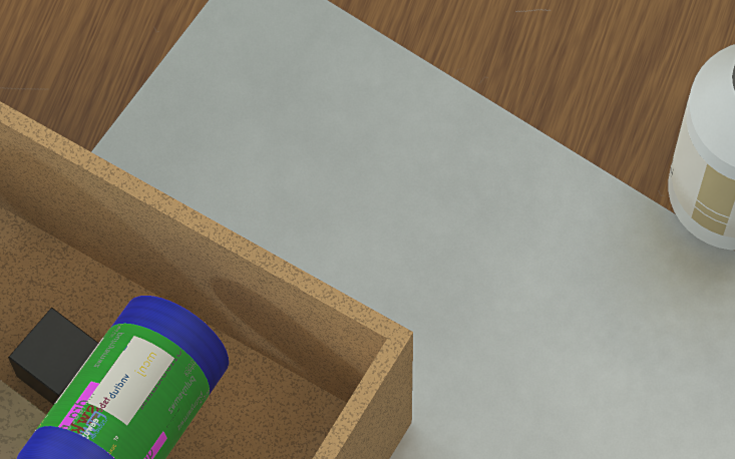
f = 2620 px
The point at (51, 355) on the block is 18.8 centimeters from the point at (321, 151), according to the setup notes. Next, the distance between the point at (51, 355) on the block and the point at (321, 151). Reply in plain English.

The stated value is 18.8 centimeters.

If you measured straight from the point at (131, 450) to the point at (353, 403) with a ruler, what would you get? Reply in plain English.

I get 10.4 centimeters.

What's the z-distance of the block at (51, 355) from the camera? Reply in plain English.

The camera is 132.4 centimeters from the block at (51, 355).

